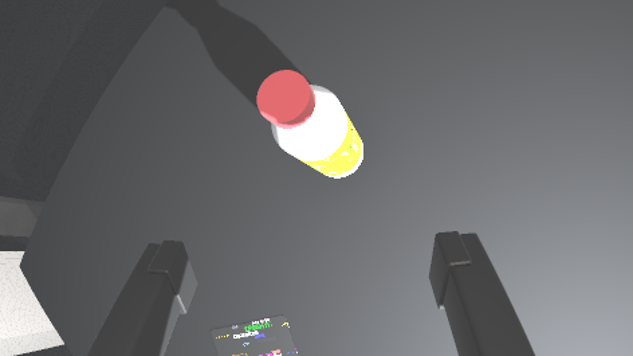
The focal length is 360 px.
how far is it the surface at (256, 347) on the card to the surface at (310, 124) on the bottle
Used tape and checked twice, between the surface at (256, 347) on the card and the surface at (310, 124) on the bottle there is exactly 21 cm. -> 21 cm
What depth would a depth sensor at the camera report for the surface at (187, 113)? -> around 33.6 cm
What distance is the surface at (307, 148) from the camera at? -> around 19.4 cm
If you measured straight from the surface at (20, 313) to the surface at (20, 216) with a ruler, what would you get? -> around 32.7 cm
